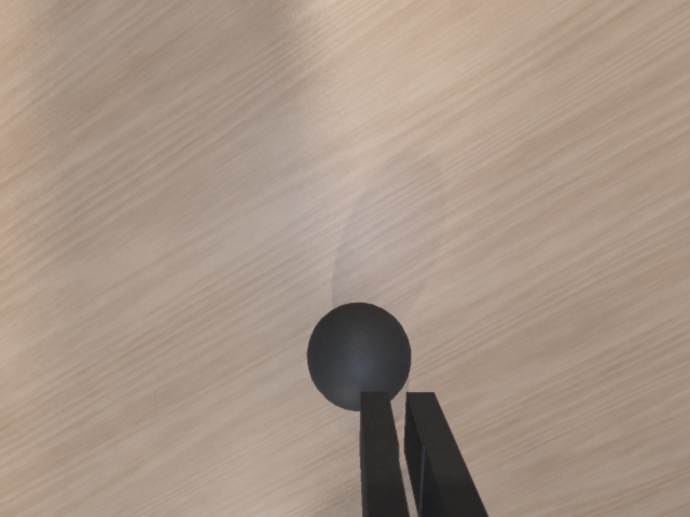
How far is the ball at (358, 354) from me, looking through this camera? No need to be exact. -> It's 15 centimeters away.
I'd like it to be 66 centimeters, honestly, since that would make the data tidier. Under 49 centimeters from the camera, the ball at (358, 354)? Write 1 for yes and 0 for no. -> 1
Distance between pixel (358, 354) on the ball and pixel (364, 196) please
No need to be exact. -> The distance is about 9 centimeters.
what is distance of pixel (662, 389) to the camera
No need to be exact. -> Roughly 21 centimeters from the viewpoint.
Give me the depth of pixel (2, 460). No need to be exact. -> 23 centimeters from the camera.
